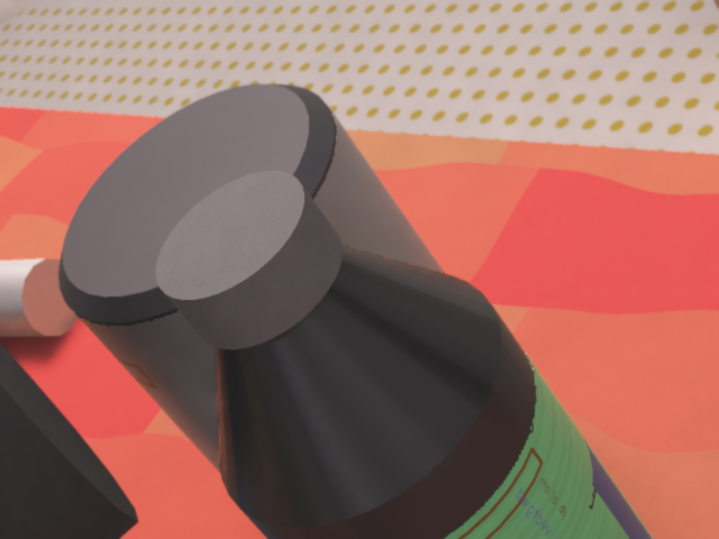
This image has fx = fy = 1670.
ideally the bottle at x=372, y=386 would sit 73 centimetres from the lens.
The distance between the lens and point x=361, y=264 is 29 centimetres.
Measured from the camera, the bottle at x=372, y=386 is 29 centimetres away.
